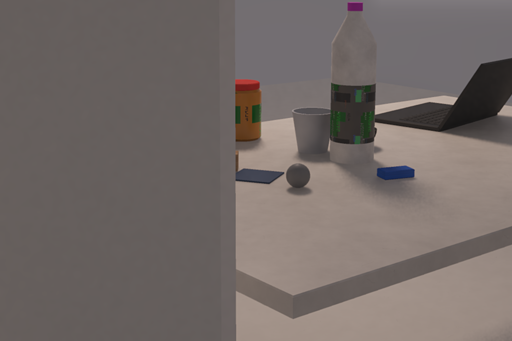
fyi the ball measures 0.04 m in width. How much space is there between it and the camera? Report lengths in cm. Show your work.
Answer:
Physical size = 4.0 cm (from the question)
Opposite edges: (287, 181), (309, 170)
Apparent size = √((309 - 287)² + (181 - 170)²) = 25 px
Focal length ≈ 860 px
Distance = focal length · physical size / apparent size = 860 · 4.0 / 25 = 137.6 cm
